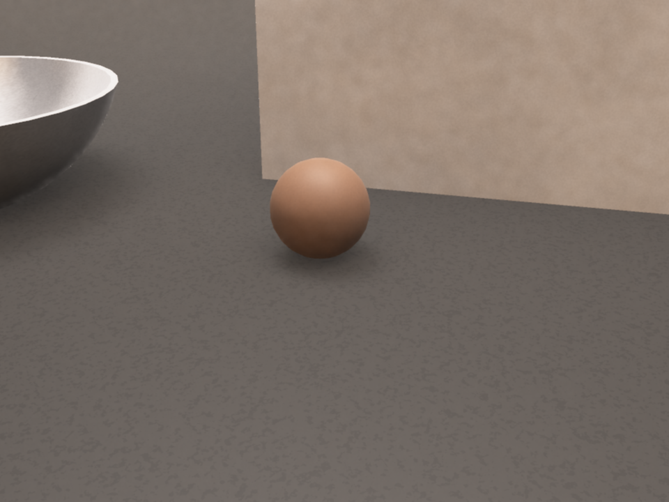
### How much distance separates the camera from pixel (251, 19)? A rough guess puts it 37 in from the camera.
Relative to the camera, pixel (251, 19) sits at a depth of 33.2 in.

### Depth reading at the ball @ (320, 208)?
The distance between the lens and the ball @ (320, 208) is 9.7 in.

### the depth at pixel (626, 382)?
The scene depth at pixel (626, 382) is 7.9 in.

